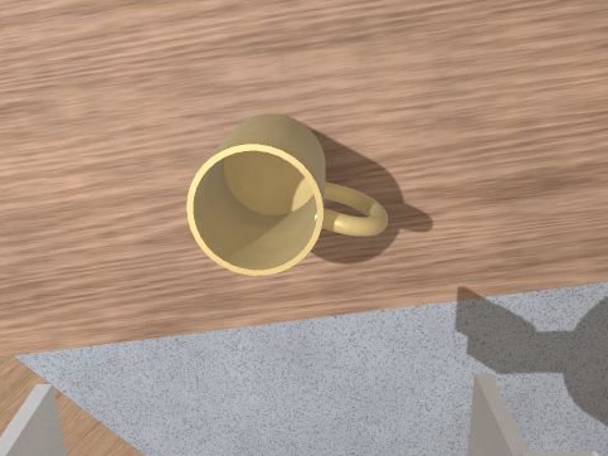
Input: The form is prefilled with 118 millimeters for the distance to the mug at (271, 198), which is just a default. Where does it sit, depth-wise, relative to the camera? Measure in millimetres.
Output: 397
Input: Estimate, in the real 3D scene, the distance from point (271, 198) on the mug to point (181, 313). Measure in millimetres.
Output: 104
